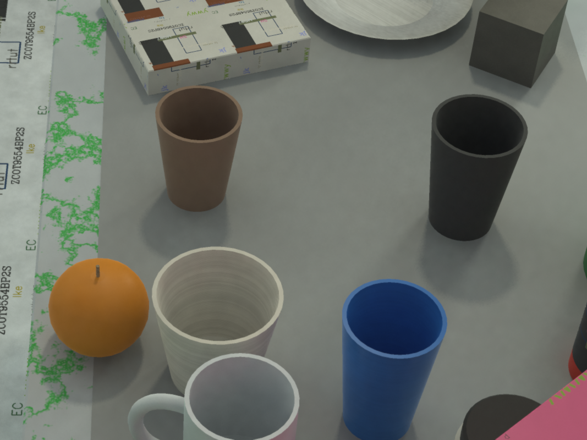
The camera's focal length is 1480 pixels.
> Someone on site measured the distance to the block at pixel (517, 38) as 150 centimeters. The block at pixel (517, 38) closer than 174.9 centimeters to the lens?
yes
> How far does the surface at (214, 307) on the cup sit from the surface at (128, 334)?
It comes to 8 centimeters.
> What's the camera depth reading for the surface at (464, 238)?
The camera is 136.4 centimeters from the surface at (464, 238).
